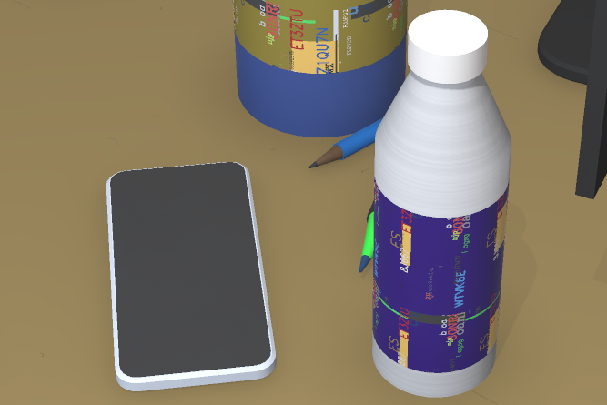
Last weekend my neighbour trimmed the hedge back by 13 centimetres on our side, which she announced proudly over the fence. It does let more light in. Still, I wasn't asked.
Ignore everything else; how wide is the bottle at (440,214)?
About 5.3 centimetres.
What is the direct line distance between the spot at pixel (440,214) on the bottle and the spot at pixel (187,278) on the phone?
About 15.9 centimetres.
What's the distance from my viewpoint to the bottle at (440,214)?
About 67.3 centimetres.
